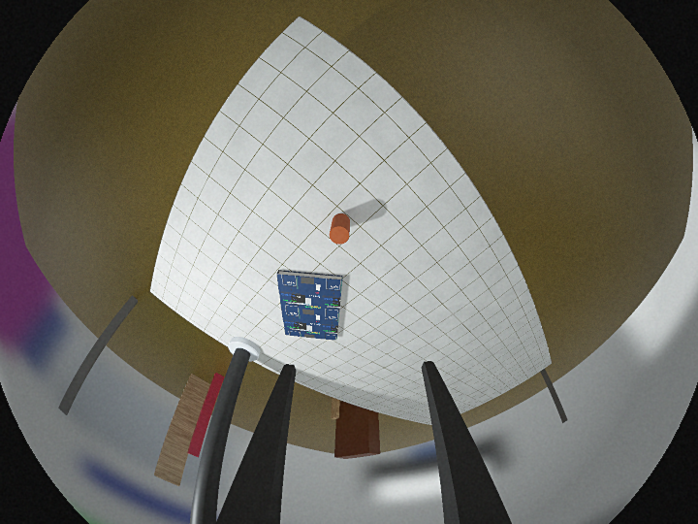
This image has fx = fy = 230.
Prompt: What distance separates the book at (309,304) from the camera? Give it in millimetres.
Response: around 436 mm

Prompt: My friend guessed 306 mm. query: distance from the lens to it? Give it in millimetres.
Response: around 436 mm

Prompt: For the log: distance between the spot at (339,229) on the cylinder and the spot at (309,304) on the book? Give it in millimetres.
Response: around 190 mm

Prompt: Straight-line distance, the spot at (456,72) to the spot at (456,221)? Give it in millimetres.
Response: around 780 mm

